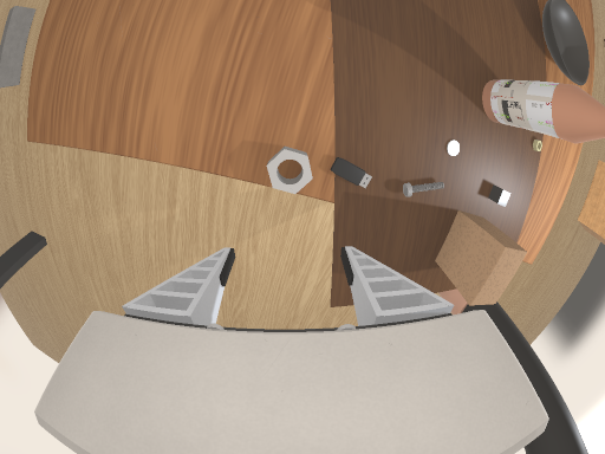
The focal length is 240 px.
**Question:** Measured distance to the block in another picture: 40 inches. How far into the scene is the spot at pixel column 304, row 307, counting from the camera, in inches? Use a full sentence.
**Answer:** The spot at pixel column 304, row 307 is at a depth of 55.4 inches.

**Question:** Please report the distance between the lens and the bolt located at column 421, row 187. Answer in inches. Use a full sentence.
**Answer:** The depth of the bolt located at column 421, row 187 is 9.3 inches.

